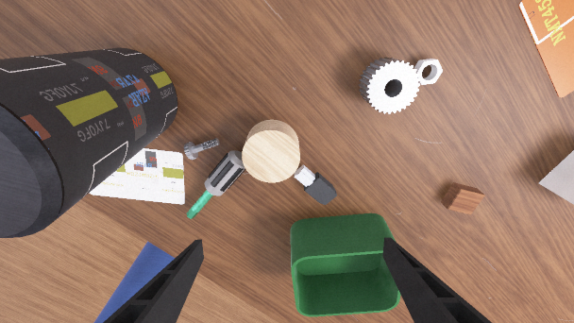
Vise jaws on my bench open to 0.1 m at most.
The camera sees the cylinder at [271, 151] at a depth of 0.192 m.
